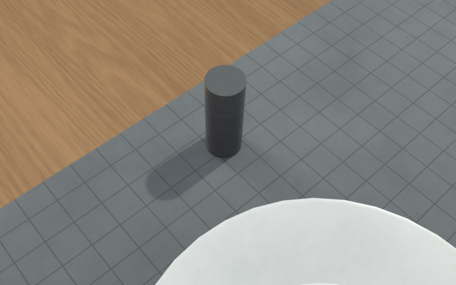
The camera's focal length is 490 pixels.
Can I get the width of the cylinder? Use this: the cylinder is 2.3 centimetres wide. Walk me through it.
Physical size: about 2.3 cm (given)
There's nothing to calculate: the width is 2.3 cm.
